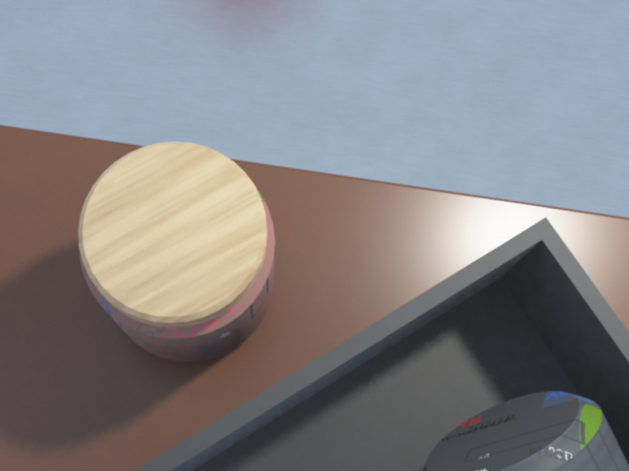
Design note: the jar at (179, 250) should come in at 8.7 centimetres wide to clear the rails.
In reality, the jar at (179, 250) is 7.7 centimetres wide.
